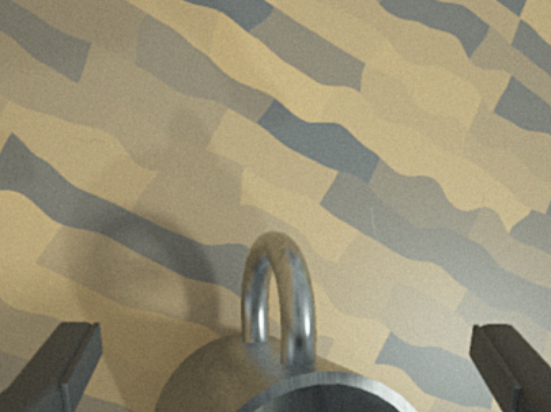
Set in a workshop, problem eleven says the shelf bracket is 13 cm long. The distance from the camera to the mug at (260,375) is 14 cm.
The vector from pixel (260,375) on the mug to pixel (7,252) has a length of 10.1 cm.
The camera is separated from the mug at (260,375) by 14 cm.
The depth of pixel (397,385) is 22.2 cm.
